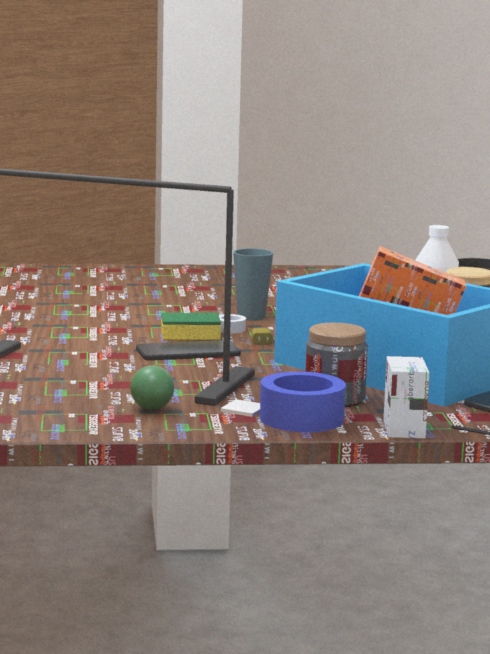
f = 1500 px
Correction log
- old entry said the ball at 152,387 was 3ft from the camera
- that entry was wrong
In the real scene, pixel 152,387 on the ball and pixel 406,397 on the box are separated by 1ft, point to point.
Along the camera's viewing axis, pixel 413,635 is 11ft out.
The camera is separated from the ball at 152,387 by 6ft.
